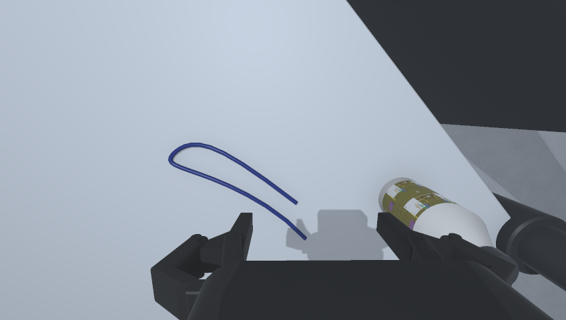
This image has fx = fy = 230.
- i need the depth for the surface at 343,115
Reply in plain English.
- The distance between the lens and the surface at 343,115 is 12.4 in.
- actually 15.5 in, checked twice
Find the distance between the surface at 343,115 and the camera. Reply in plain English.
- In camera coordinates, the surface at 343,115 has a depth of 15.5 in.
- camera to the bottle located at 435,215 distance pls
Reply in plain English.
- The scene depth at the bottle located at 435,215 is 11 in.
